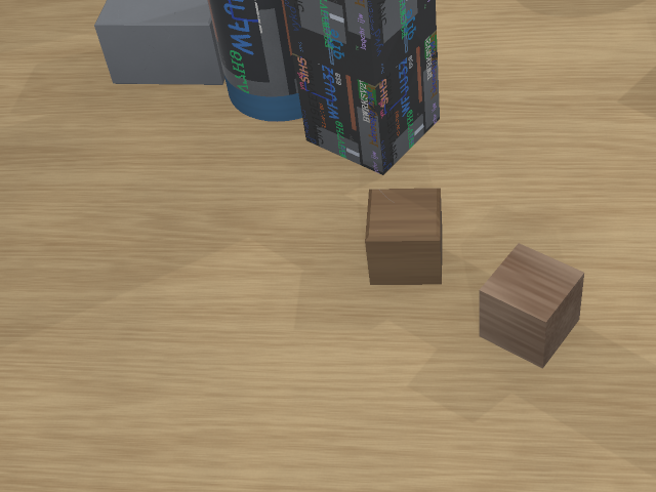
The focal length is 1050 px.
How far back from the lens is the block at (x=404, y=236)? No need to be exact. 0.4 metres.
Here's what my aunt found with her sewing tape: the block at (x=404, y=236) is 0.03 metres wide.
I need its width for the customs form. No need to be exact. 0.03 metres.
